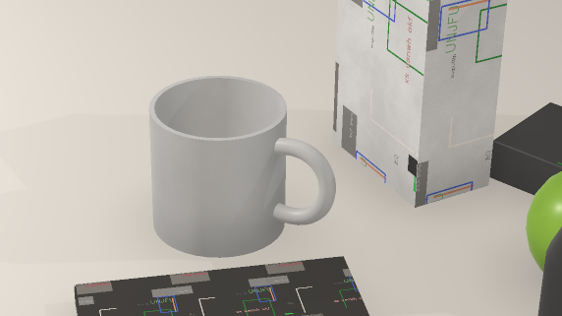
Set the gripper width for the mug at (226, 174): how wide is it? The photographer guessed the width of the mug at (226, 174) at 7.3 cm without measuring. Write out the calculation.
Distance ≈ 87.8 cm
Edge pixels: (152, 169), (328, 162)
Size in the image = √((328 - 152)² + (169 - 162)²) = 176 px
Focal length ≈ 1540 px
Physical size = distance · size in the image / focal length = 87.8 · 176 / 1540 = 10.0 cm
